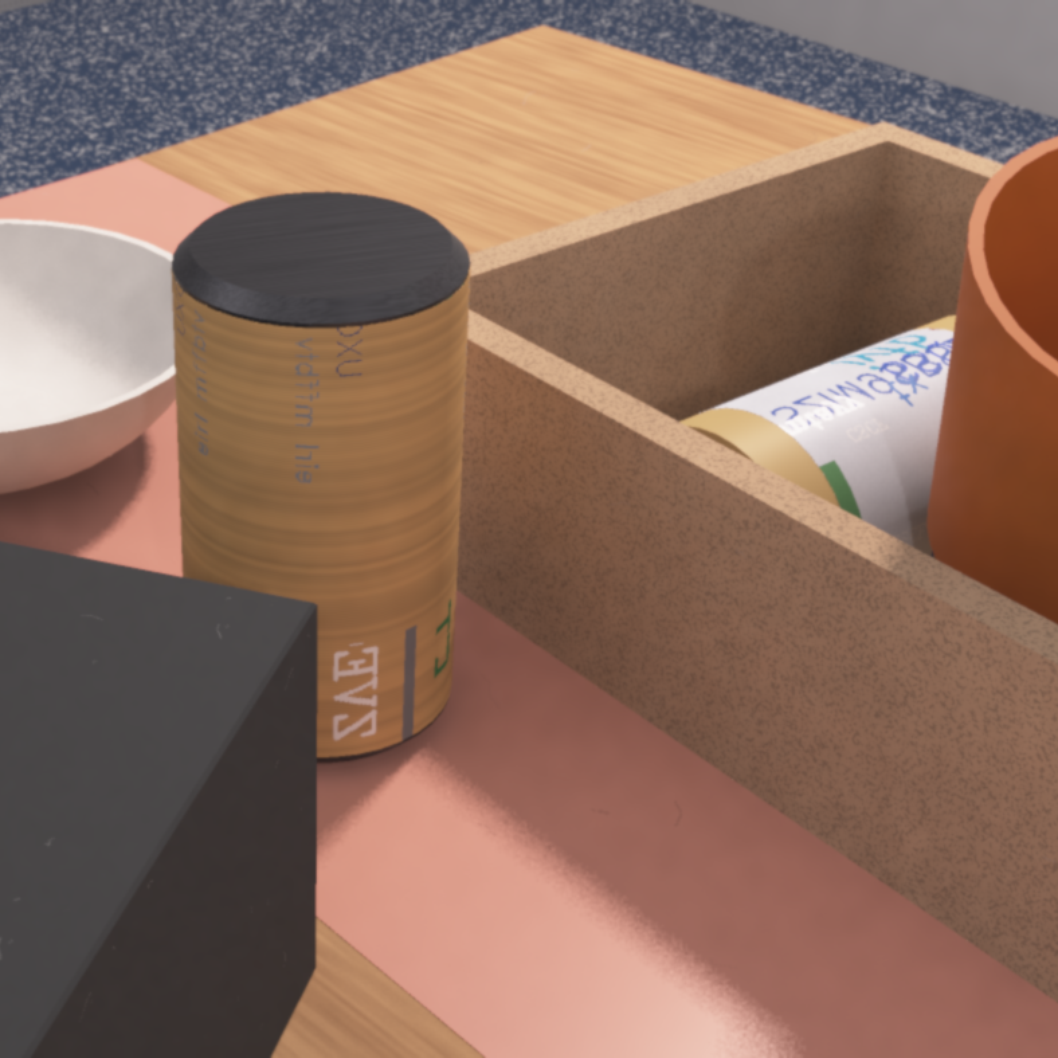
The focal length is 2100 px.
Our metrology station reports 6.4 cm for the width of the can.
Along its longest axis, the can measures 13.3 cm.
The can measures 6.4 cm across.
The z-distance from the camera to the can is 45.1 cm.
